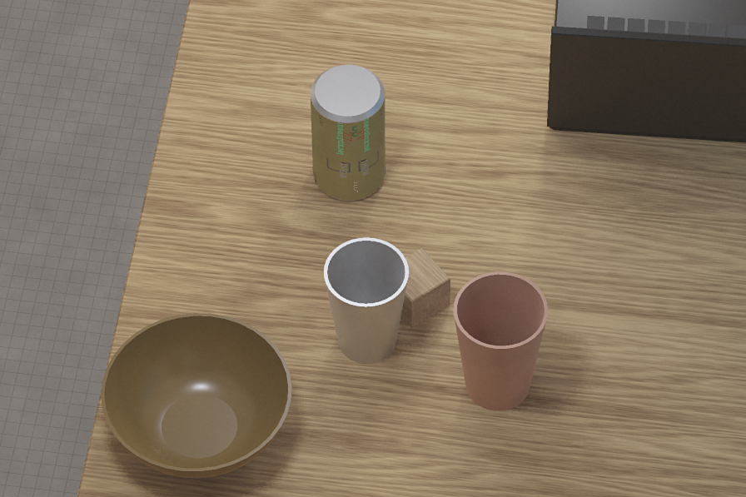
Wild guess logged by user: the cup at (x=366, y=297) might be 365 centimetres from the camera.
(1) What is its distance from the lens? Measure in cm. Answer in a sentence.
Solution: The distance between the lens and the cup at (x=366, y=297) is 306 centimetres.
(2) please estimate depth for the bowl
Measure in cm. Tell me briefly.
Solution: The bowl is at a depth of 303 centimetres.
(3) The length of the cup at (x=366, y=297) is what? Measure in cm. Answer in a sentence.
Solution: The span of the cup at (x=366, y=297) along its longest direction is 11 centimetres.
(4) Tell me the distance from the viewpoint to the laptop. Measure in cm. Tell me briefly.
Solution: The scene depth at the laptop is 306 centimetres.
